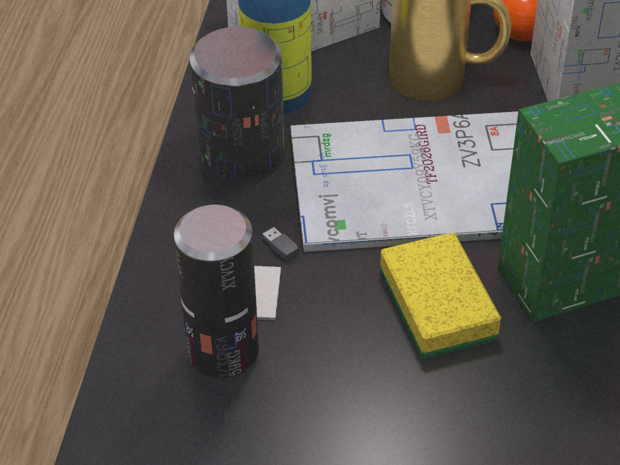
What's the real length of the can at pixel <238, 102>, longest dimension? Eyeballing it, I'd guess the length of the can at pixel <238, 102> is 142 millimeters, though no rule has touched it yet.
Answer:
126 millimeters
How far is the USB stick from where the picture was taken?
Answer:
1089 millimeters
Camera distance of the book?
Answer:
1138 millimeters
